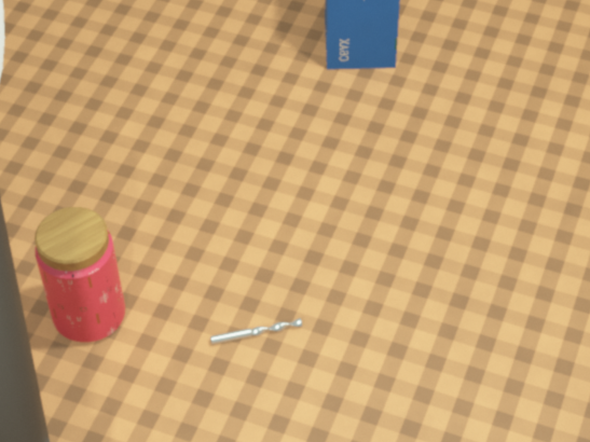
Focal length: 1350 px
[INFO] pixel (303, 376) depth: 122.6 centimeters
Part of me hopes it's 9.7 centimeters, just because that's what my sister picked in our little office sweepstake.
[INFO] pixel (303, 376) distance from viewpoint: 122.6 centimeters
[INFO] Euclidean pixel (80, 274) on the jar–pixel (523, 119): 52 centimeters
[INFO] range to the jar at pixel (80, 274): 117 centimeters
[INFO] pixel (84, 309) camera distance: 120.7 centimeters
